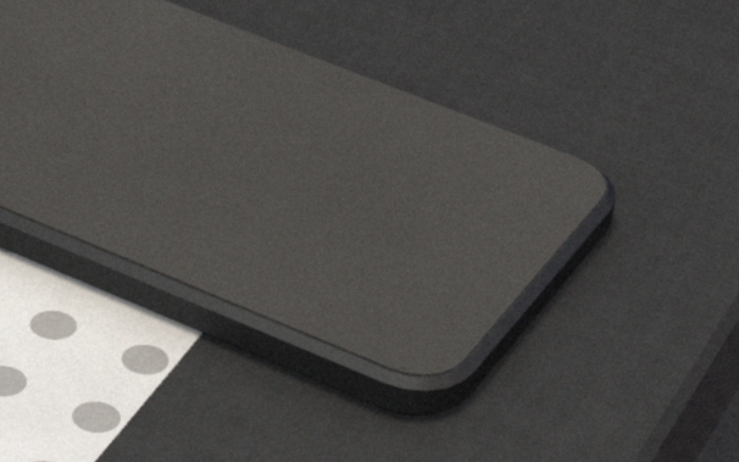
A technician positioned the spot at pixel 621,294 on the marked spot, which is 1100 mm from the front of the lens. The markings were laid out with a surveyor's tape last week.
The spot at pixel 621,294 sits 1100 mm from the camera.
